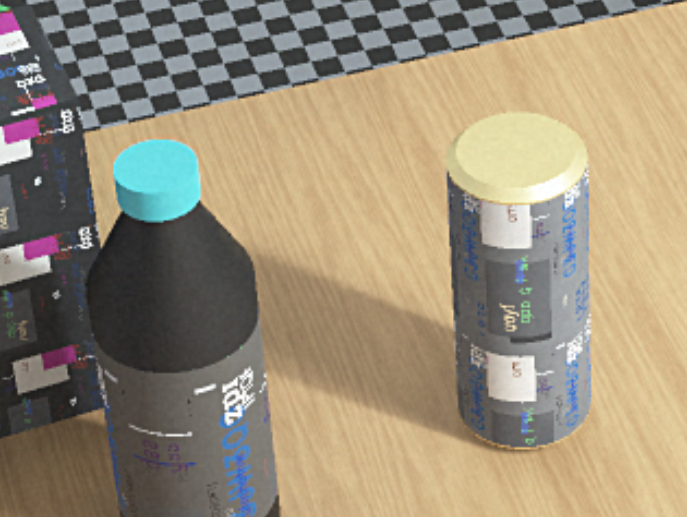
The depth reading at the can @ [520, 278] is 1185 mm.
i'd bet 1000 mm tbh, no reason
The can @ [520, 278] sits 1185 mm from the camera.
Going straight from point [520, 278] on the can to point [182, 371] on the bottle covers 137 mm.
